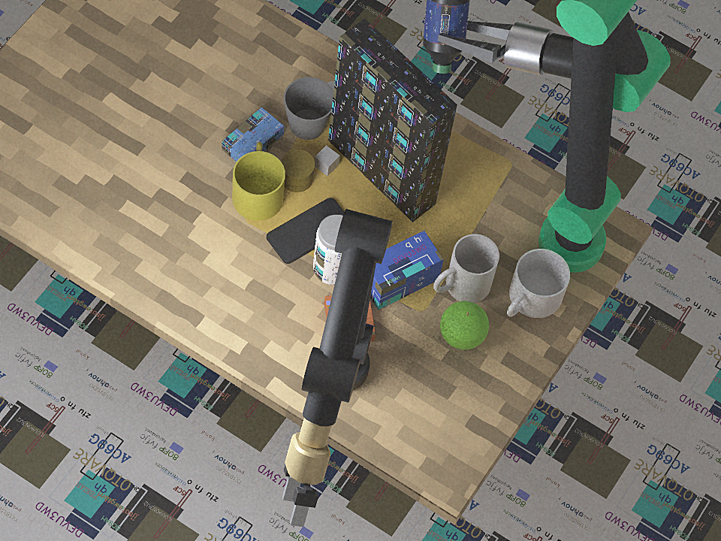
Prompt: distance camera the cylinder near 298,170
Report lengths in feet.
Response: ~10.9 ft

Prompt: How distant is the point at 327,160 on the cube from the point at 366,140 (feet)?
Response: ~0.3 ft

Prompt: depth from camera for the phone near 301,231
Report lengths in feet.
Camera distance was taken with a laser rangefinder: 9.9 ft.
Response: 9.9 ft

